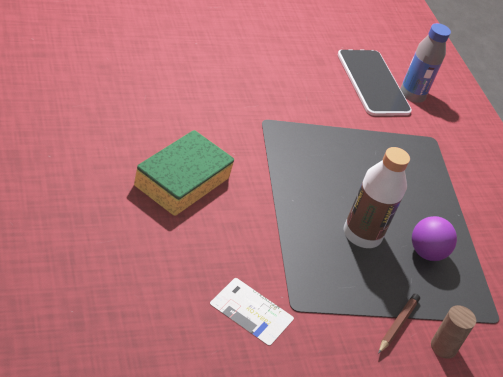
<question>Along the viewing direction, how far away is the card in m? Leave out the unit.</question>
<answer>1.052</answer>
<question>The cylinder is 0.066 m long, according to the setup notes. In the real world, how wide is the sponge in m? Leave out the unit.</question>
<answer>0.077</answer>
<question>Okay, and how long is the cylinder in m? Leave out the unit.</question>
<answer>0.066</answer>
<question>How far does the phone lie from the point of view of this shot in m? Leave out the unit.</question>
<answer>1.39</answer>
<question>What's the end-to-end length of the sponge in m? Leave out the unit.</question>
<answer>0.114</answer>
